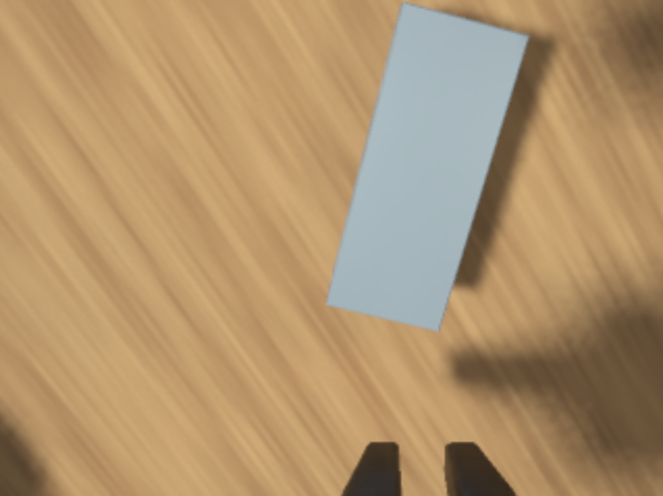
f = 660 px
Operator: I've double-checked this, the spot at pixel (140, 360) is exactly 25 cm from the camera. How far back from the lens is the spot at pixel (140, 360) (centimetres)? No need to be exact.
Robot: The stated value is 25 cm.
